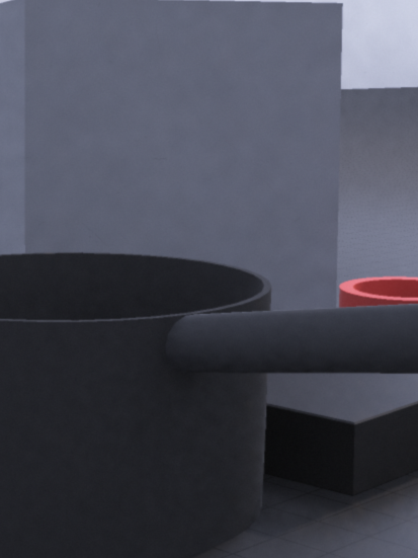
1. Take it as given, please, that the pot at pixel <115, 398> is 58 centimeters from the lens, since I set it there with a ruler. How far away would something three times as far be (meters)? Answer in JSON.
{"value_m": 1.74}
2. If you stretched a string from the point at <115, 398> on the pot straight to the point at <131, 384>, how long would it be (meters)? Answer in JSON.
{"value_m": 0.008}
